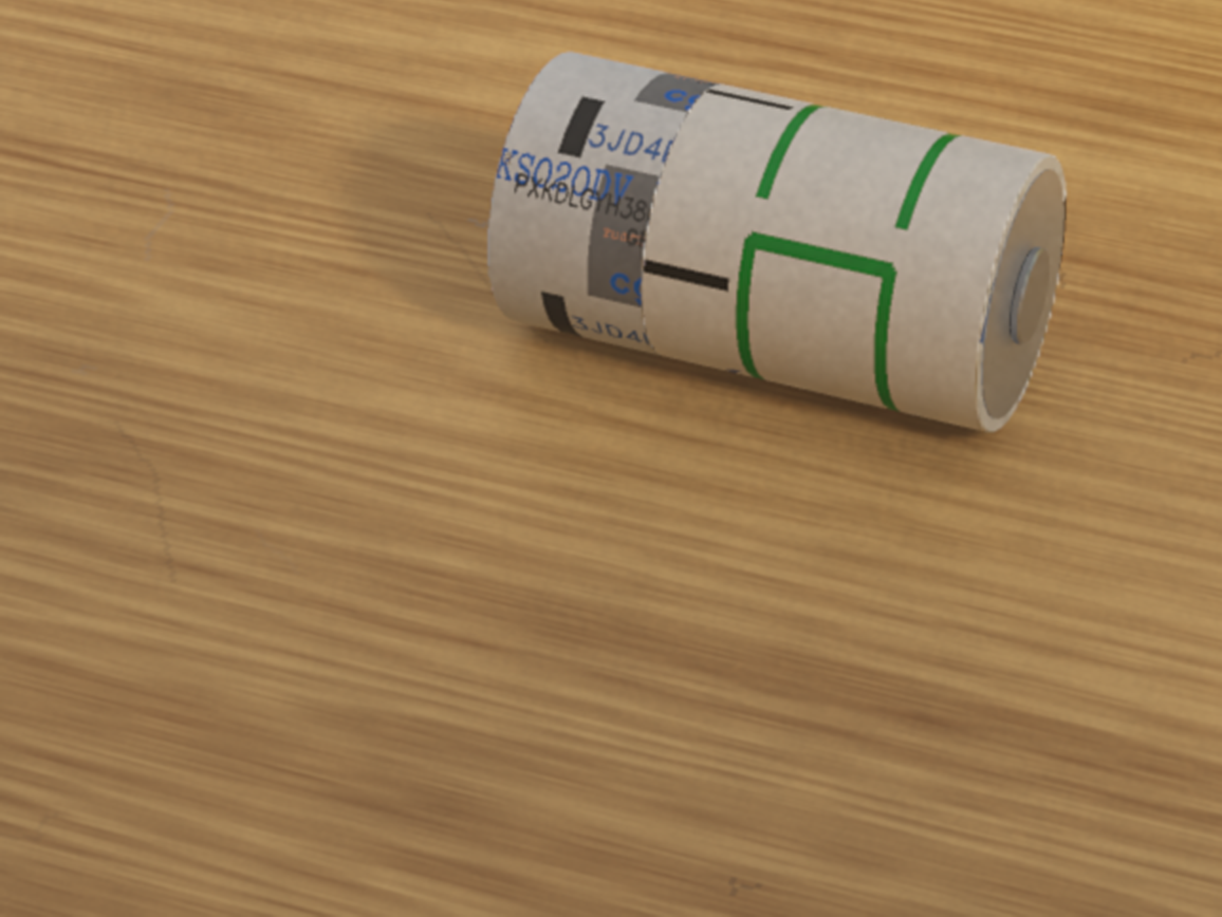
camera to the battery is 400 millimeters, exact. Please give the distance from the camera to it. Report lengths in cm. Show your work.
Distance ~ 40.0 cm (your figure)
No estimate is needed, so the answer is 40.0 cm.
